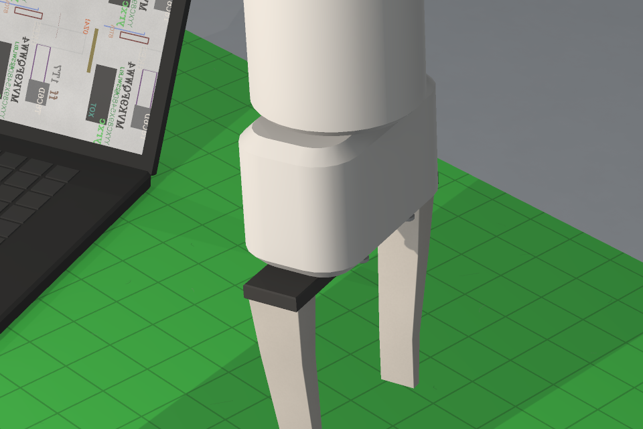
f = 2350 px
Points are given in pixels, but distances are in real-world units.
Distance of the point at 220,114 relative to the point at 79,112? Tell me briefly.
About 0.12 metres, straight-line.

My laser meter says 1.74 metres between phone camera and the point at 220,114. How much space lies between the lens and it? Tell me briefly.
The camera is 1.74 metres from the point at 220,114.

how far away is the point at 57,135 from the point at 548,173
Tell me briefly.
It comes to 1.59 metres.

